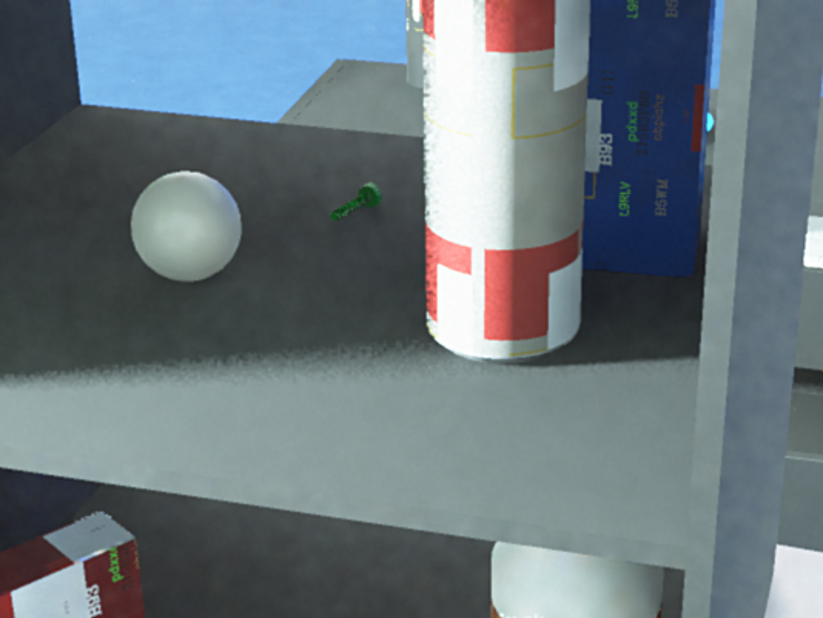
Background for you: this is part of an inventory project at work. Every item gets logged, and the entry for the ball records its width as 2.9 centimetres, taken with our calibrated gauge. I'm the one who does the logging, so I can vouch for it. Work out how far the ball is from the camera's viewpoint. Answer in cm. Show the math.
Real size = 2.9 cm, as given
Edge pixels: (131, 227), (239, 227)
Size in pixels = 239 - 131 = 108 px
Focal length ≈ 1790 px
Distance from the camera = focal length * real size / size in pixels = 1790 * 2.9 / 108 = 48.1 cm
